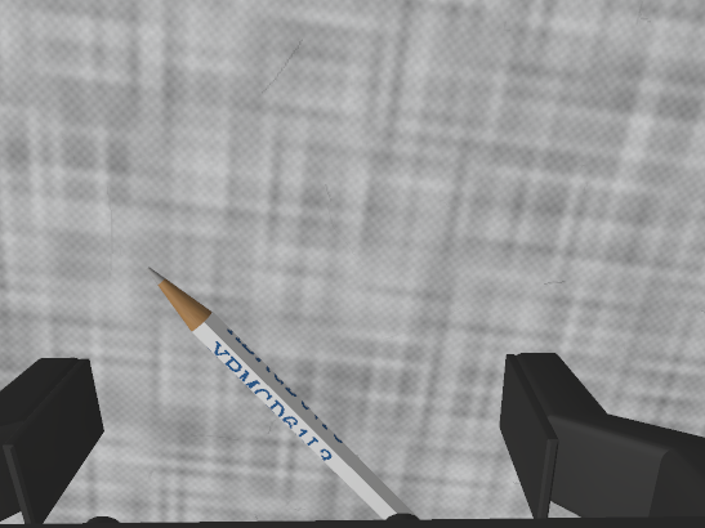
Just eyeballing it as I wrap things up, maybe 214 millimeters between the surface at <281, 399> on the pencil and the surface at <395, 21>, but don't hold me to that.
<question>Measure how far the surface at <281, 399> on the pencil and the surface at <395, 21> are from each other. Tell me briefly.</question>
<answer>Approximately 84 millimeters.</answer>
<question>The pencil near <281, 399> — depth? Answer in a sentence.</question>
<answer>The camera is 133 millimeters from the pencil near <281, 399>.</answer>
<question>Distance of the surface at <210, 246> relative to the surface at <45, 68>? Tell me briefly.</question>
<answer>About 47 millimeters apart.</answer>
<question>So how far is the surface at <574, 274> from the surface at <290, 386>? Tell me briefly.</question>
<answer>Estimated: 71 millimeters.</answer>
